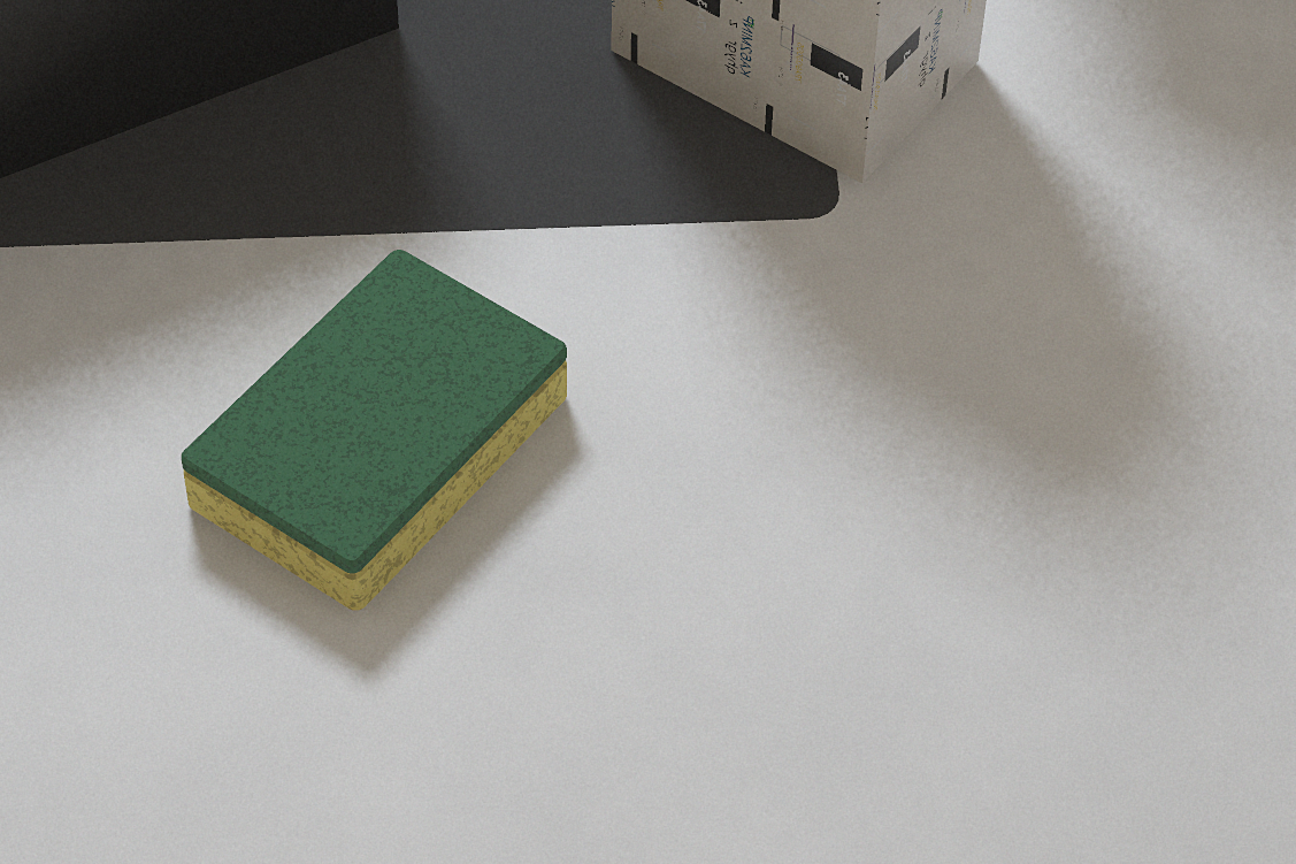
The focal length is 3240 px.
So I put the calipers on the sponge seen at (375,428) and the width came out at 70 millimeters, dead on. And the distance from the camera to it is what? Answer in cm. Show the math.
Actual span ≈ 7.0 cm, as given
Edge pixels: (294, 345), (461, 506)
Apparent span = √((461 - 294)² + (506 - 345)²) = 232 px
Depth = focal length · actual span / apparent span = 3240 · 7.0 / 232 = 97.8 cm
